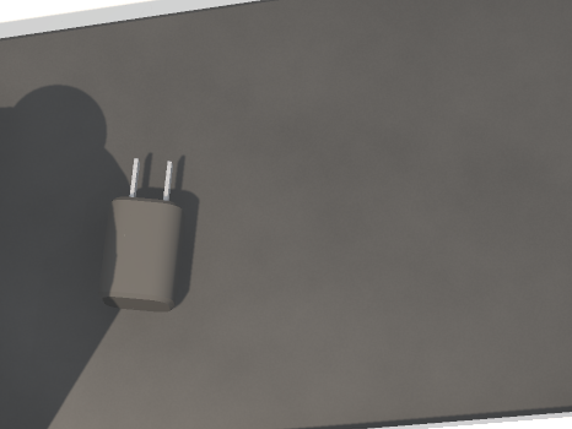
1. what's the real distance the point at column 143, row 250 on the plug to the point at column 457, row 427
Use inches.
5.2
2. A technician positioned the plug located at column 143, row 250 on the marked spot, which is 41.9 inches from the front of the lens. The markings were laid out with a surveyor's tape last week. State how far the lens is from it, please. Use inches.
41.9
